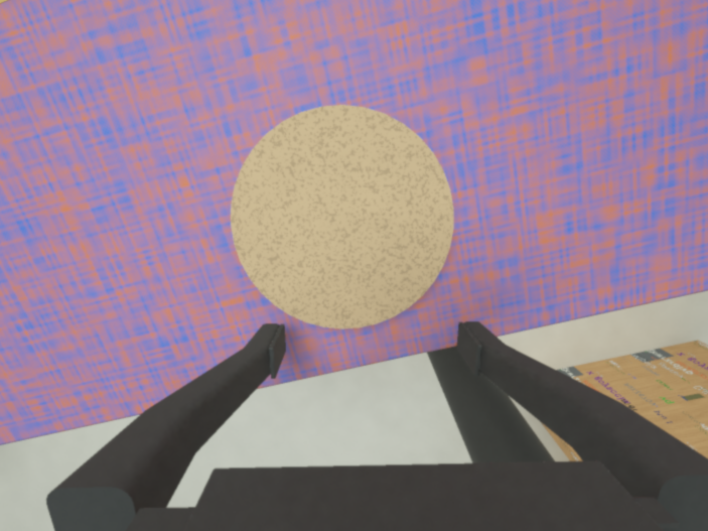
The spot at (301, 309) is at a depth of 14.4 centimeters.
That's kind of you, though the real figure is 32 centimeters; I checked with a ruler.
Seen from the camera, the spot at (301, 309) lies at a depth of 32 centimeters.
